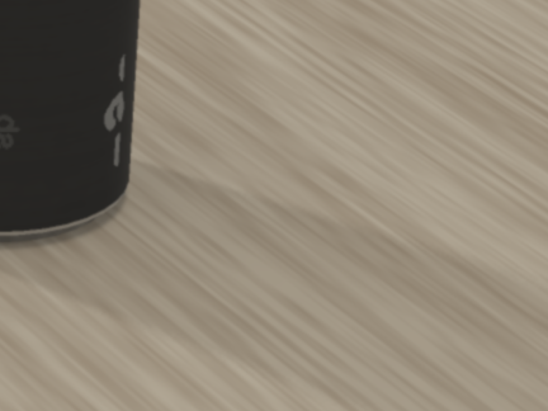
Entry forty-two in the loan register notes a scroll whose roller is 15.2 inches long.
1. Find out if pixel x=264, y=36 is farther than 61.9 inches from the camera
no
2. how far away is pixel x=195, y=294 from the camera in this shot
Its depth is about 30.9 inches.
